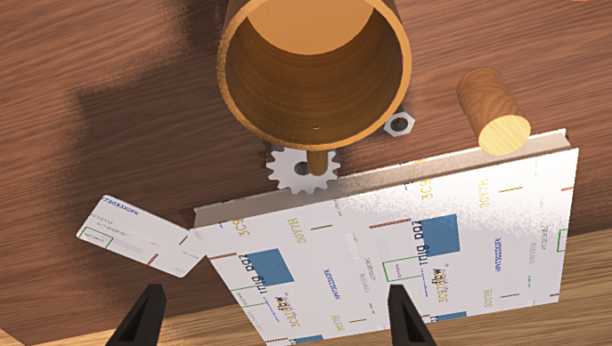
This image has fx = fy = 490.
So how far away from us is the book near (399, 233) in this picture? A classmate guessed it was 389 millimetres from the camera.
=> 331 millimetres
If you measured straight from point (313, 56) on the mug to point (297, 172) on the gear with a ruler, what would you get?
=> 78 millimetres
